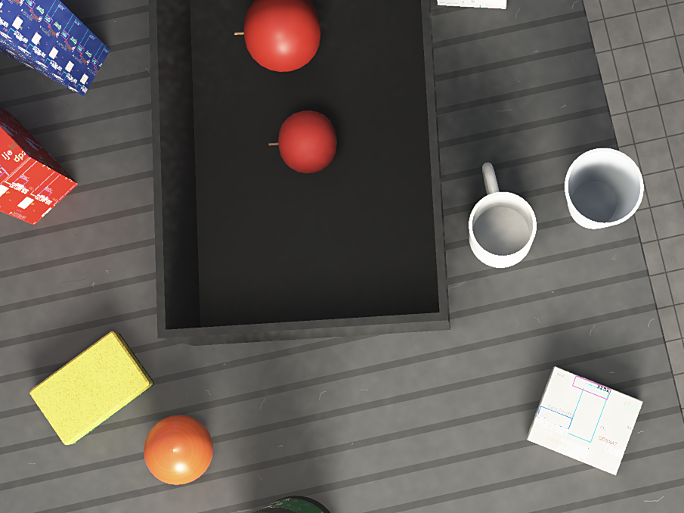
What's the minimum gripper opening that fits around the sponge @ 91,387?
7 centimeters.
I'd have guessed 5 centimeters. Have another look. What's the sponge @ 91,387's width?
7 centimeters.
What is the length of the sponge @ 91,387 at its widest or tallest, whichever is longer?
10 centimeters.
